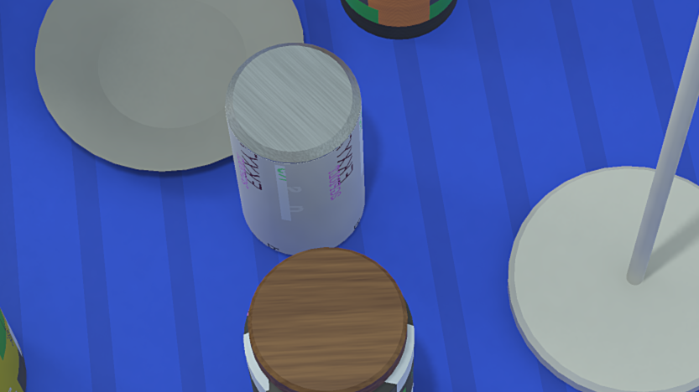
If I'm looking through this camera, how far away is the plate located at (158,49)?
1.081 m.
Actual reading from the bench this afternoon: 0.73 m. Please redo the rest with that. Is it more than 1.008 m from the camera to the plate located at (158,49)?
nope
